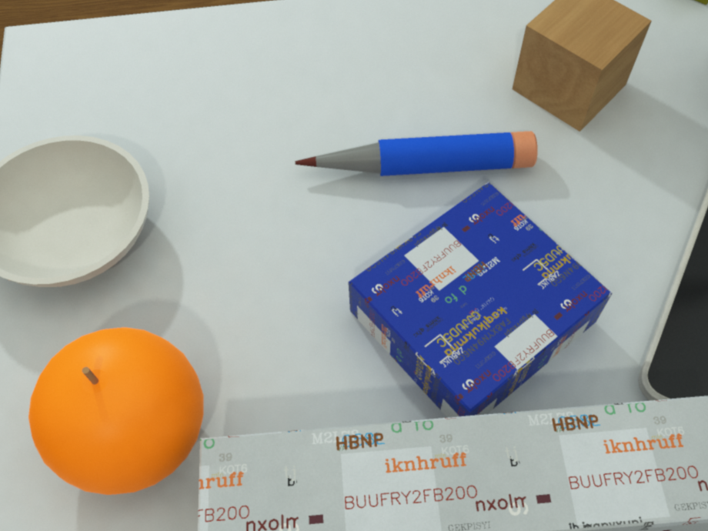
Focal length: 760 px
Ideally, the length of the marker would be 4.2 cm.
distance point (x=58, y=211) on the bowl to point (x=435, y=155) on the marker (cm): 18.5
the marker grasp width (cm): 1.7
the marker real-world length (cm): 12
